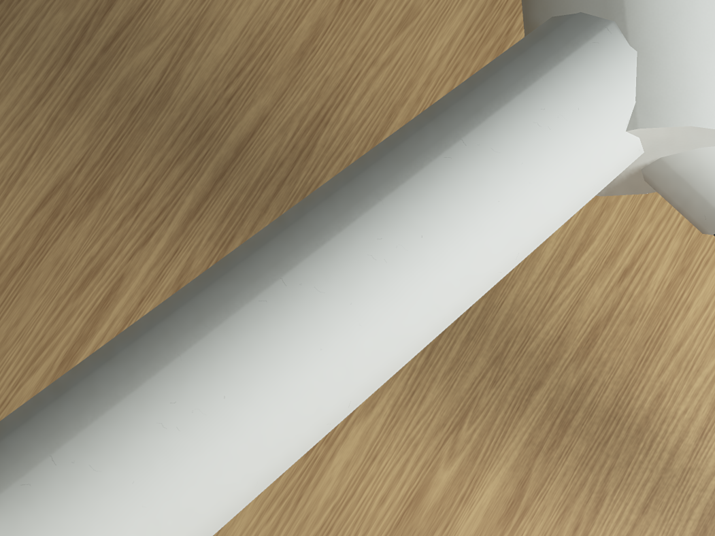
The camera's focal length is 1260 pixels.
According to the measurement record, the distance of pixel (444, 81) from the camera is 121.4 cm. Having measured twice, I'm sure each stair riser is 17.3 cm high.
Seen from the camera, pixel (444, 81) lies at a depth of 121.4 cm.
